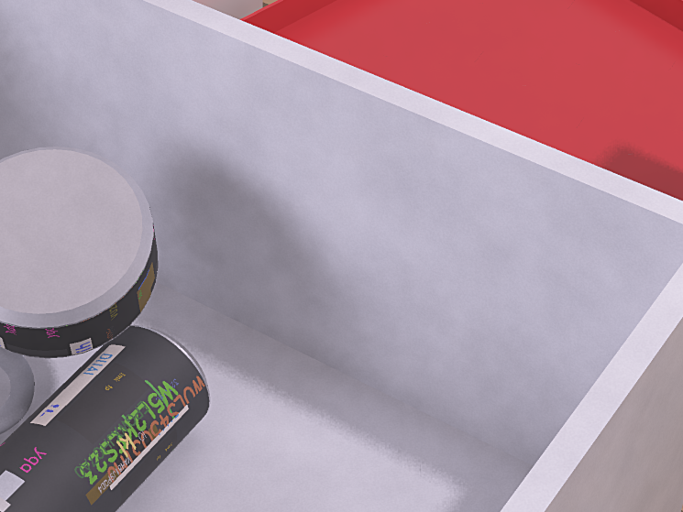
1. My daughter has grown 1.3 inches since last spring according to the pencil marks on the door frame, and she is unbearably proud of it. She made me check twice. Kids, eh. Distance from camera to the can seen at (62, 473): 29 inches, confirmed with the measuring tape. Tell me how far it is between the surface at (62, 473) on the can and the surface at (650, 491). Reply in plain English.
9 inches
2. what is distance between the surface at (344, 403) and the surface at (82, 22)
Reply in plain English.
8 inches
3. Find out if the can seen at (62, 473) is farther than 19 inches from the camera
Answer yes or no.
Yes
